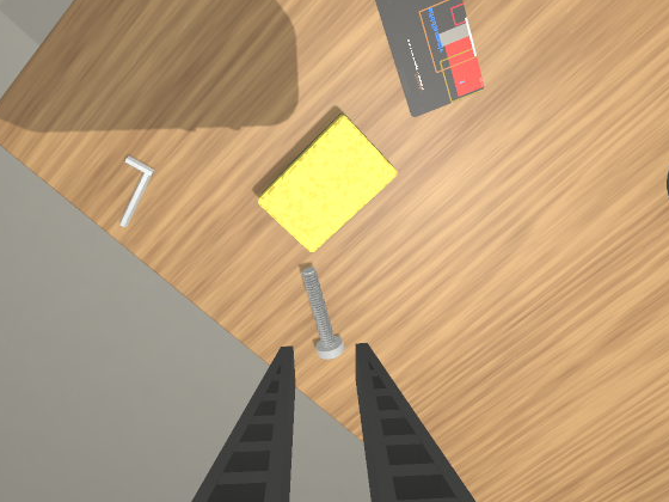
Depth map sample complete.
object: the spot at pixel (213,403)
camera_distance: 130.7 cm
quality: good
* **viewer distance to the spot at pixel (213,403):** 130.7 cm
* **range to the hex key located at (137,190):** 35.5 cm
